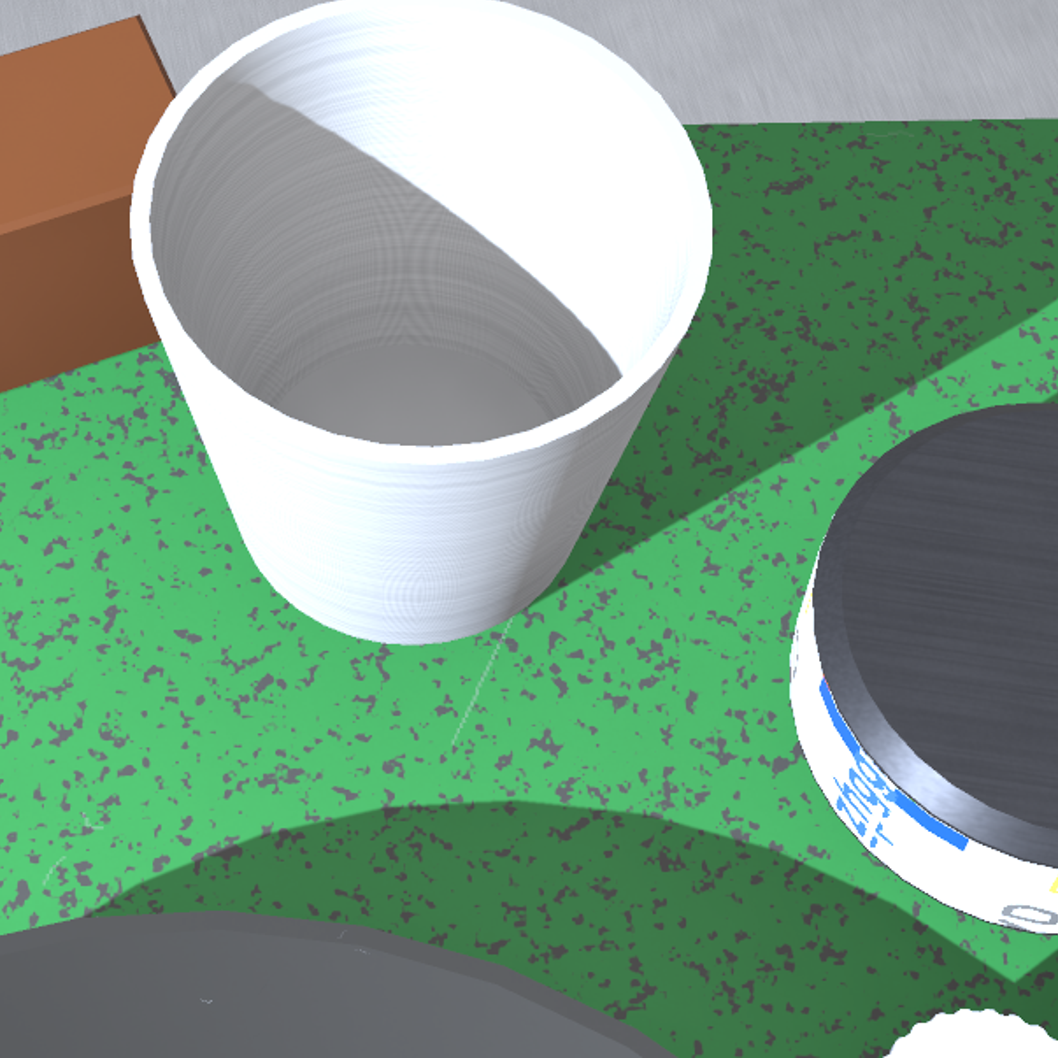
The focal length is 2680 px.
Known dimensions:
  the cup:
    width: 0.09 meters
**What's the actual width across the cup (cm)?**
The physical width of the cup comes out to 9 cm.

